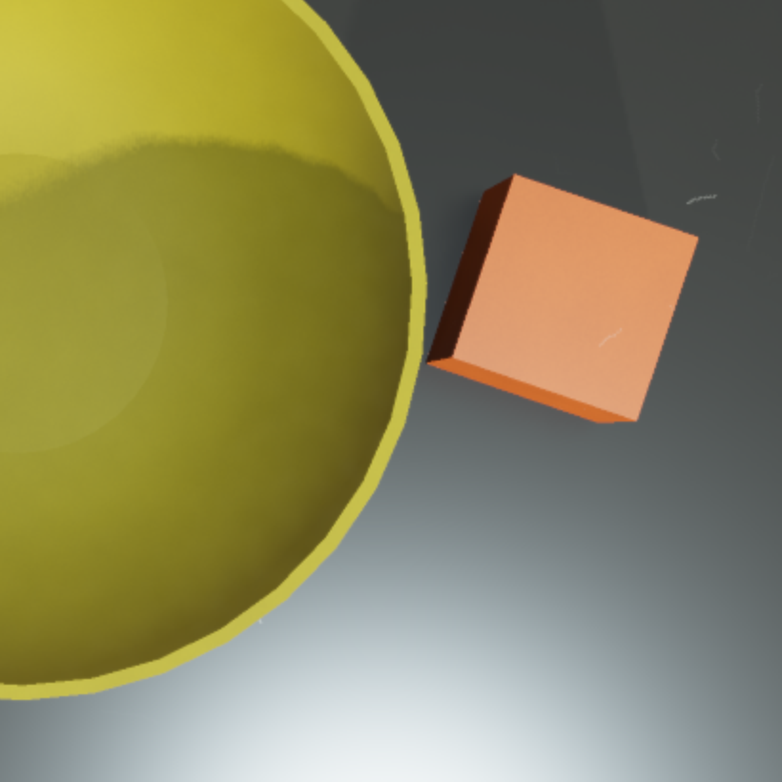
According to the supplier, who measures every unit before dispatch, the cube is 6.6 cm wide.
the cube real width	6.6 cm
